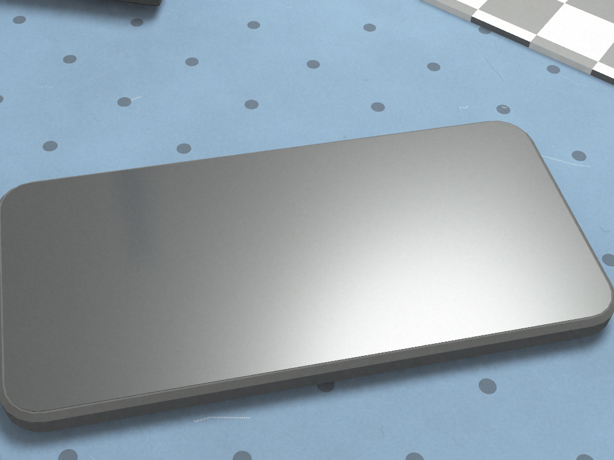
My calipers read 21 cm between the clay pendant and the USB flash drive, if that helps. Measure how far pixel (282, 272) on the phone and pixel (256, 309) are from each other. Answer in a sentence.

My estimate is 1.4 cm.

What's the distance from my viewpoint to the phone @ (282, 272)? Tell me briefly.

23.9 cm.

